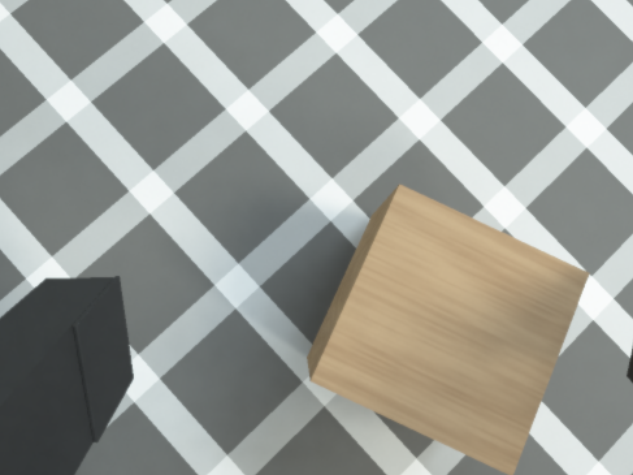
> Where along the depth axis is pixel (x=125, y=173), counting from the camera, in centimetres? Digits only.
15.9
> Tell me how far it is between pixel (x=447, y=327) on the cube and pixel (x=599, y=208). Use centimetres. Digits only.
8.2
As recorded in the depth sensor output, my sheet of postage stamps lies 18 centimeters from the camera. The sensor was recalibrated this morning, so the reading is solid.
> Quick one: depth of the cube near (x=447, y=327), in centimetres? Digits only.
11.3
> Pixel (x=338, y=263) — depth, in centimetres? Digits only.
15.9
